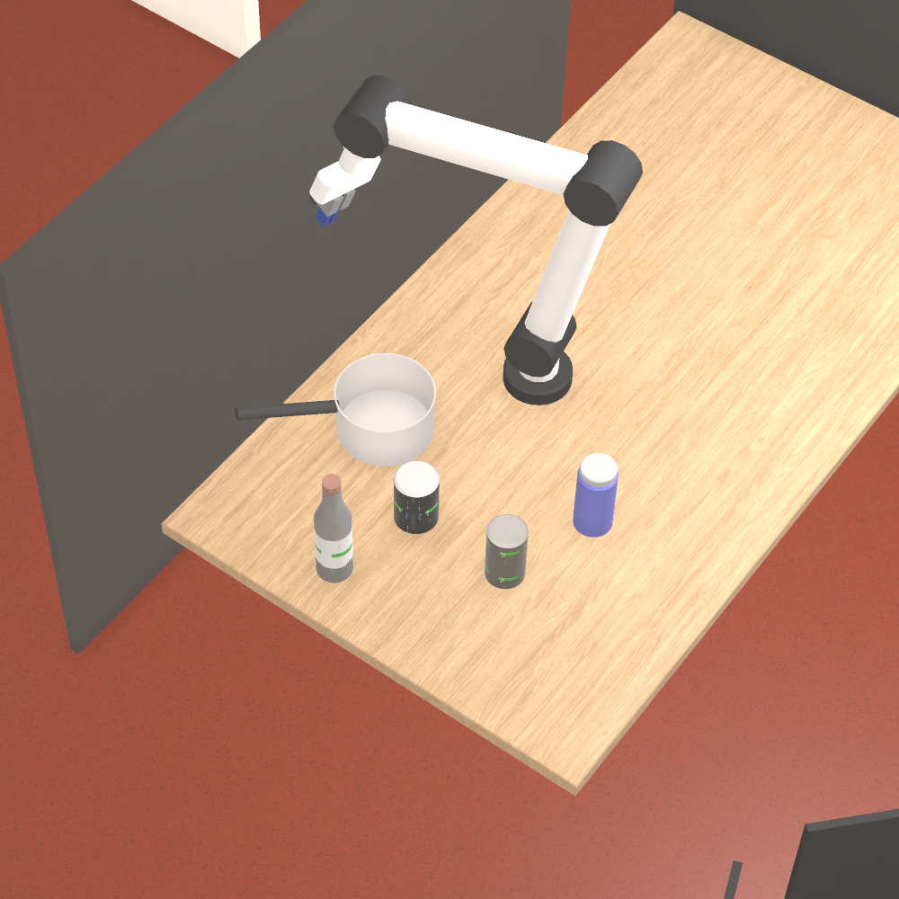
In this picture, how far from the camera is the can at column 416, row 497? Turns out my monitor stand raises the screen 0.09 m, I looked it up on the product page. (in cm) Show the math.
True size: about 7.2 cm
Opposite edges: (394, 497), (439, 497)
Apparent size = 439 - 394 = 45 px
Focal length: about 2350 px
Depth = focal length * true size / apparent size = 2350 * 7.2 / 45 = 376.0 cm
